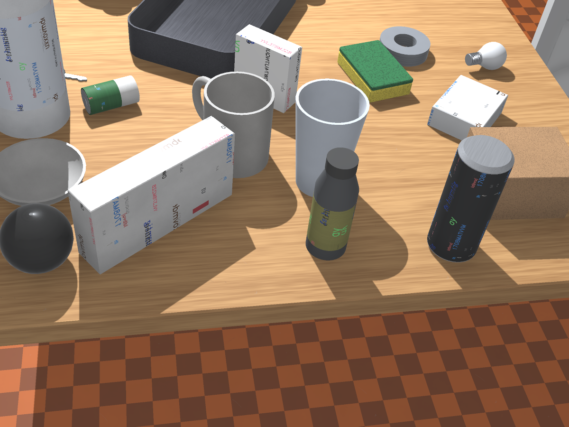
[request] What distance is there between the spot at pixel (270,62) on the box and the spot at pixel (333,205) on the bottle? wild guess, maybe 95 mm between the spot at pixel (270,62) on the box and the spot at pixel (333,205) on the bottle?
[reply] 254 mm.
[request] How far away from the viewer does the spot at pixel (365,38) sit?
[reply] 1035 mm.
